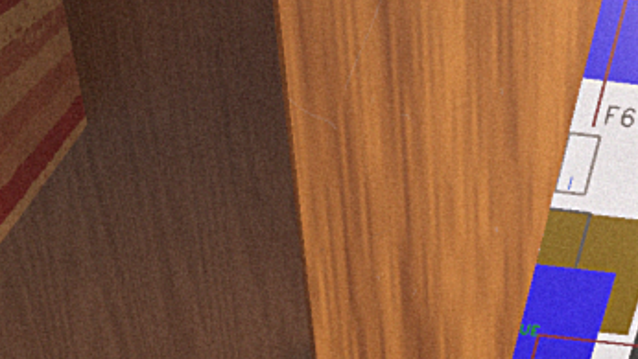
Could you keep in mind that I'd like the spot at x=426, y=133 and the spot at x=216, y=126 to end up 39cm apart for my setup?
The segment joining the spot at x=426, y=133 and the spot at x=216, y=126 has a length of 89cm.
